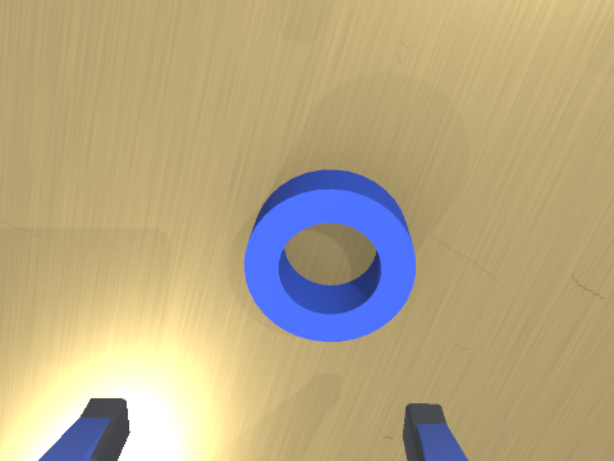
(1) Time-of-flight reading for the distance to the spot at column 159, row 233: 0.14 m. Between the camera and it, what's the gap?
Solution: 0.14 m
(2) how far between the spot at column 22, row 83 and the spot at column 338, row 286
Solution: around 0.09 m
